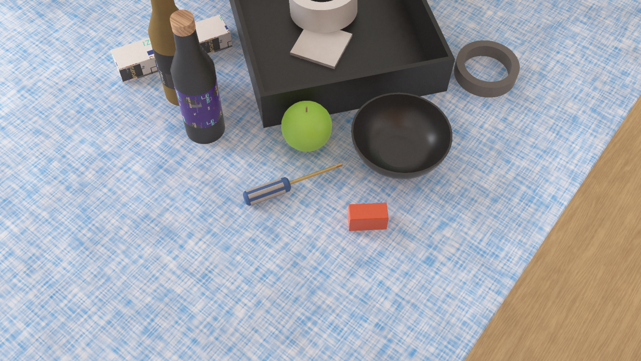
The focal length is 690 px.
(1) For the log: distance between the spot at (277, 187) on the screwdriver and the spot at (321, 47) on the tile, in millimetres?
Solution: 288 mm
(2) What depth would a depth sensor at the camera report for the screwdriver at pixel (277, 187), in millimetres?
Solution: 983 mm
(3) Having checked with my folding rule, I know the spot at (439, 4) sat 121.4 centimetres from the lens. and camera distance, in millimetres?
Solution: 1214 mm
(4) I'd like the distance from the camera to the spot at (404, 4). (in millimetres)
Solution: 1201 mm
